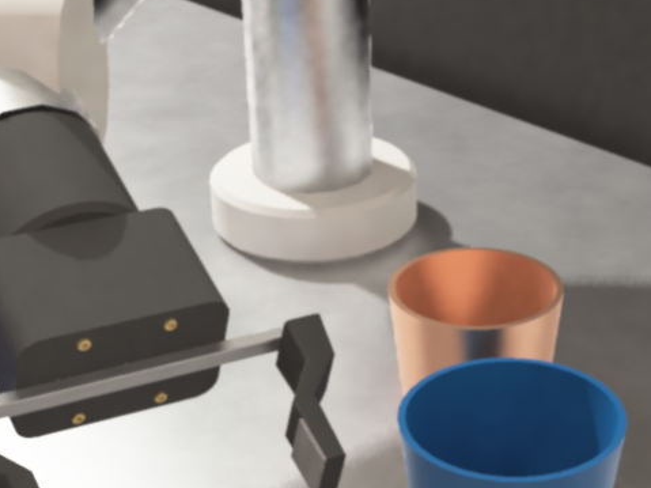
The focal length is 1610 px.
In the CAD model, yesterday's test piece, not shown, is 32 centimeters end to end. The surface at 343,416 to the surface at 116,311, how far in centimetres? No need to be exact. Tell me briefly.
The distance from the surface at 343,416 to the surface at 116,311 is 22 centimeters.
